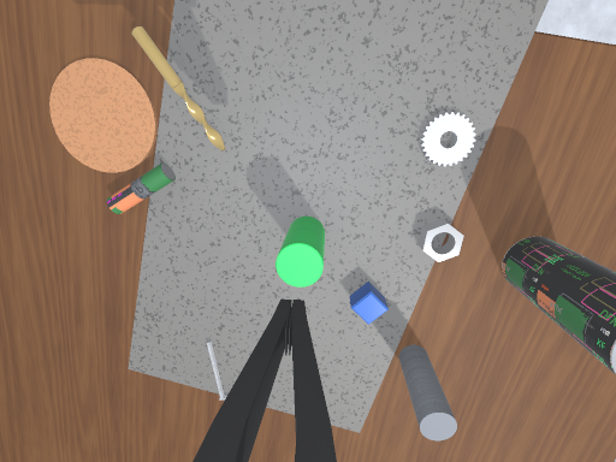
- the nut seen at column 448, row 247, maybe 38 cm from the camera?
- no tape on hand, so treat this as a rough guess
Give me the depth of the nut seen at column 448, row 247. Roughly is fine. Approx. 30 cm.
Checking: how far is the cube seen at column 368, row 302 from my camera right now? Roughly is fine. Approx. 30 cm.
